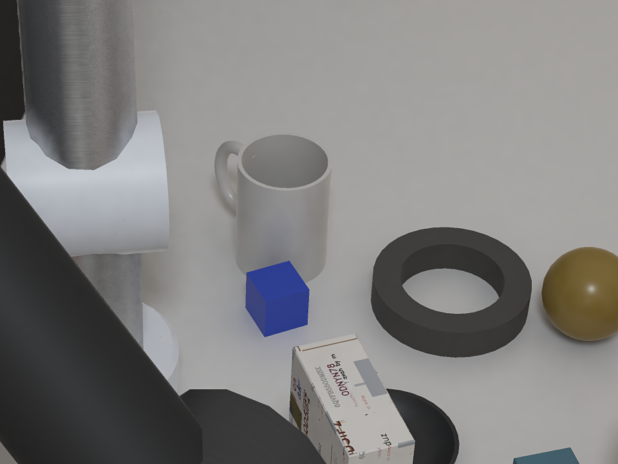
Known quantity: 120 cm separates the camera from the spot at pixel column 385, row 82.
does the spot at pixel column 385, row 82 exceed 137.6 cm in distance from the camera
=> no
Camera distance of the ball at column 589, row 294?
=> 98.2 cm
